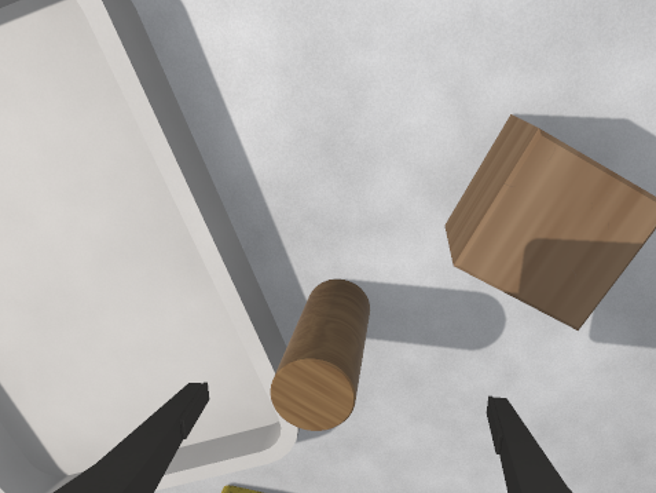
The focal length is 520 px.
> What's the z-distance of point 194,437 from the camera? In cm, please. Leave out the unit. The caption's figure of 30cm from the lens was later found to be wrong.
26
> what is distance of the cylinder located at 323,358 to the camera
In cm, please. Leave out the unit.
16.4
